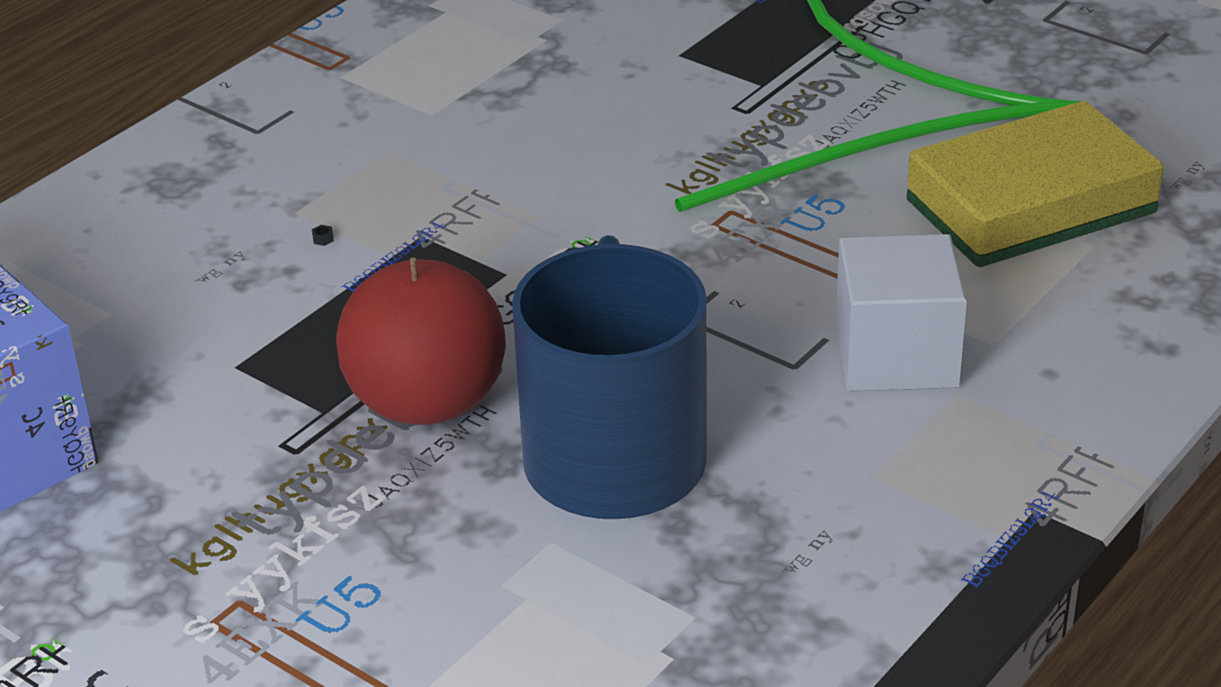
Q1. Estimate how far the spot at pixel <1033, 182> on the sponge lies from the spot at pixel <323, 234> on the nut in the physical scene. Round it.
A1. approximately 13 inches

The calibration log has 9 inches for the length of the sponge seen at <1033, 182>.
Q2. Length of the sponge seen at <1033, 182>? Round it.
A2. 9 inches

